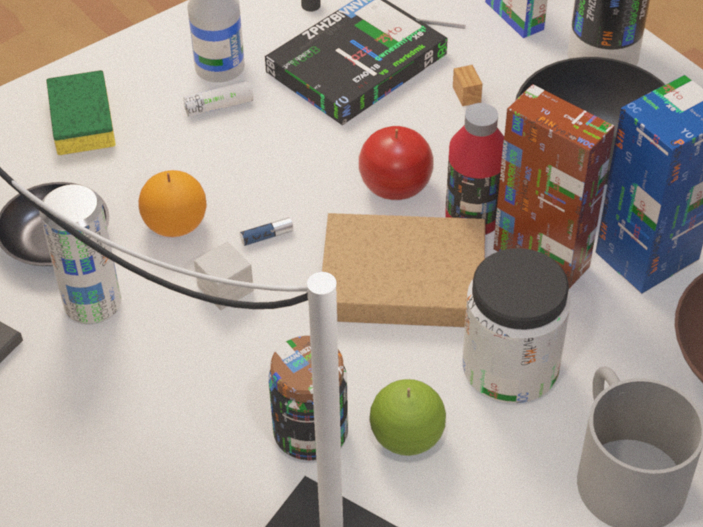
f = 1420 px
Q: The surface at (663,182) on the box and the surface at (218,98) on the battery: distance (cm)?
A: 49 cm
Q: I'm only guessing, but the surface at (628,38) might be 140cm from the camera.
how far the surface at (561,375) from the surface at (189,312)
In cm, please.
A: 34 cm
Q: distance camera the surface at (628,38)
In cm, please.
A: 146.7 cm
